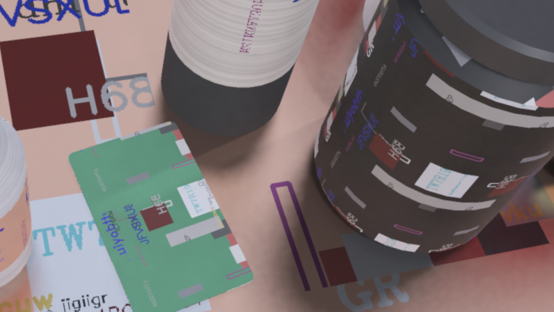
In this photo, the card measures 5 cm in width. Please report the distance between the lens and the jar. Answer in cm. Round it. 25 cm
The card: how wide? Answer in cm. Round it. 5 cm
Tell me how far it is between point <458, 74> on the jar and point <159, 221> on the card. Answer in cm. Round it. 14 cm
